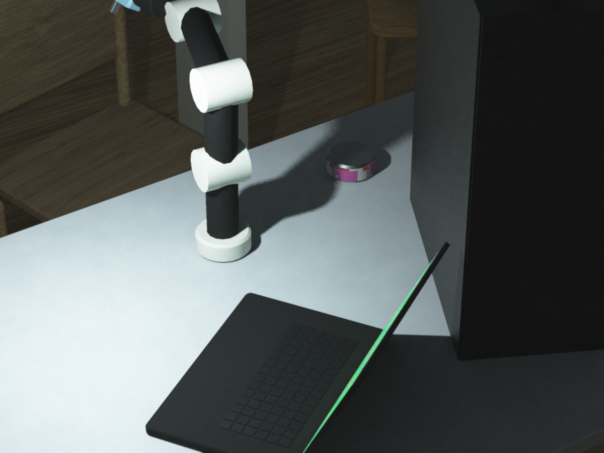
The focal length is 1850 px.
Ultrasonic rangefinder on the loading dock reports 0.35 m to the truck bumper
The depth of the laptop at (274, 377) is 2.78 m.
